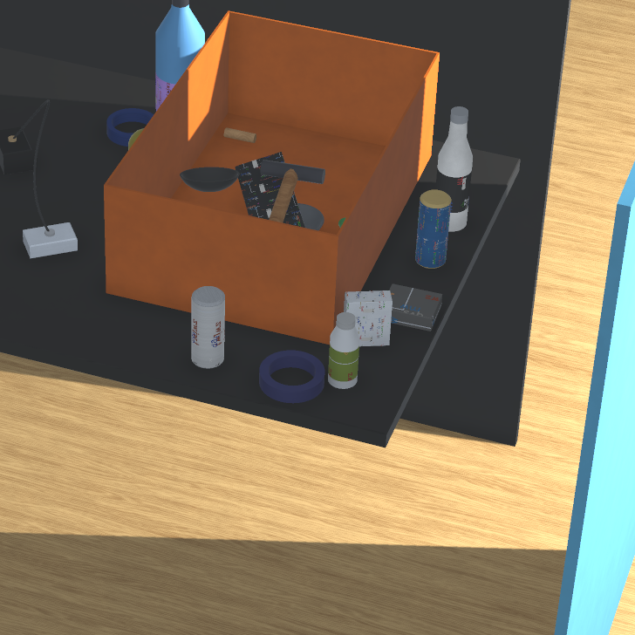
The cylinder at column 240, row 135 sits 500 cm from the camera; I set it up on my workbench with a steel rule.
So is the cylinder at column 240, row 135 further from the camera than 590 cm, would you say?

no

